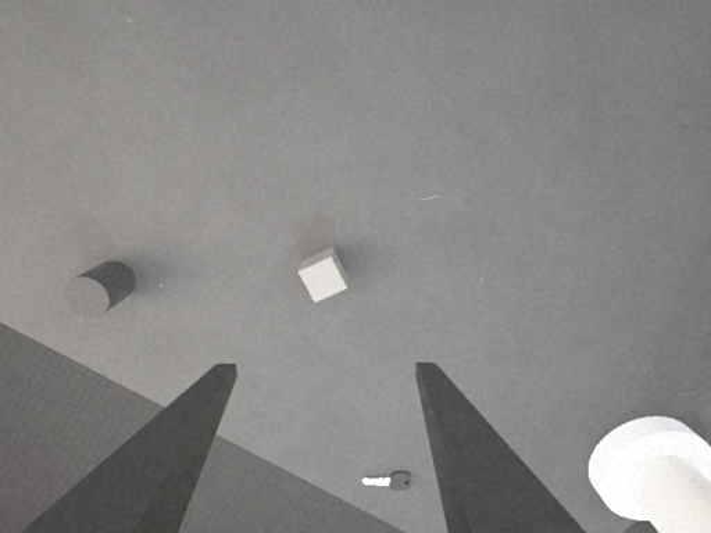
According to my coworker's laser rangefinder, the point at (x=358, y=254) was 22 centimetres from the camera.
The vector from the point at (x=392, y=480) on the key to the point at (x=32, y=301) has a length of 25.6 centimetres.
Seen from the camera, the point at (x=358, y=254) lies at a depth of 22 centimetres.
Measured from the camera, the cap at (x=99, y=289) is 19.3 centimetres away.
